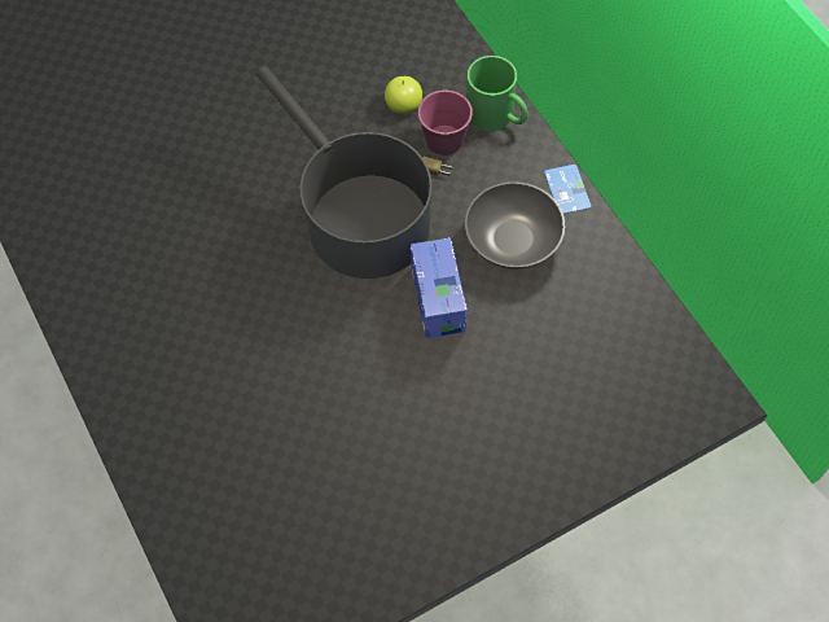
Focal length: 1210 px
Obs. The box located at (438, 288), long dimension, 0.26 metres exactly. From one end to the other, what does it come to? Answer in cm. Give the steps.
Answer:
Physical size = 26.0 cm (your figure)
Answer: 26.0 cm
